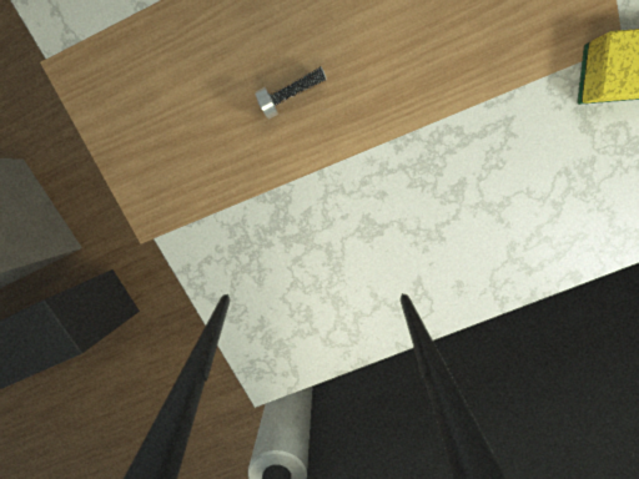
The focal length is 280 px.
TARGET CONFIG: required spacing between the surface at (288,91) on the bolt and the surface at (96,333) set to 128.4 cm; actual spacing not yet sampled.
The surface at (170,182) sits 35.2 cm from the camera.
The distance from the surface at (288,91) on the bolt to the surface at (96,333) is 119.2 cm.
